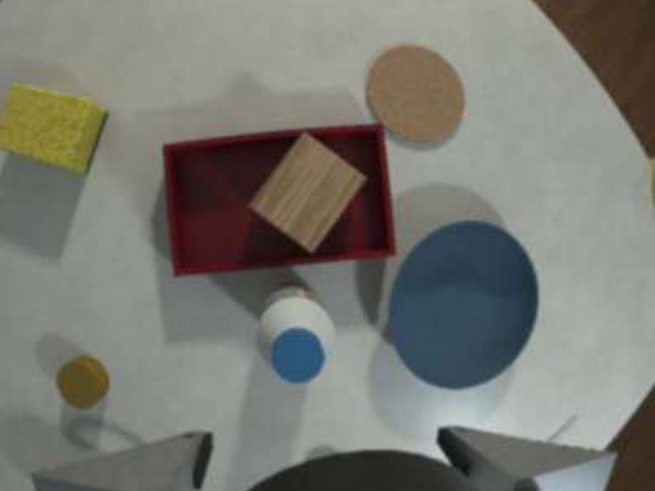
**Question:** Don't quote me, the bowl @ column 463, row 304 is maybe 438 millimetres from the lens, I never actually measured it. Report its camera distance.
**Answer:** 368 millimetres

